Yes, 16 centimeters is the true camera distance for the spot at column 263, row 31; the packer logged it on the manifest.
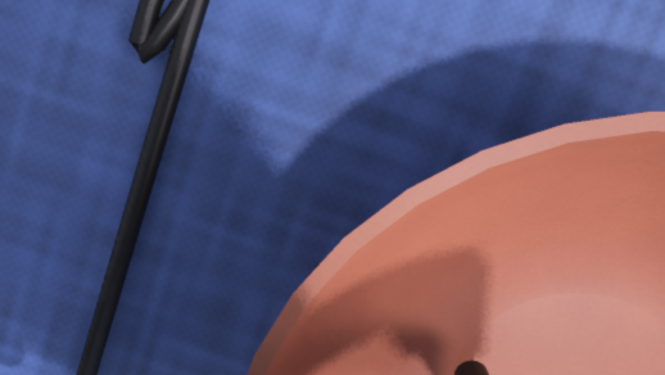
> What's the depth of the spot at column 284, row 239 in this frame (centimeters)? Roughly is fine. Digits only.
17
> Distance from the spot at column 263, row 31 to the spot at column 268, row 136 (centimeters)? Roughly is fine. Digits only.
3
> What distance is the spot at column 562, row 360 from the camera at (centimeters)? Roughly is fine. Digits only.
17
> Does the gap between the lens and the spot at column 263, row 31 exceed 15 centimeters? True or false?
true
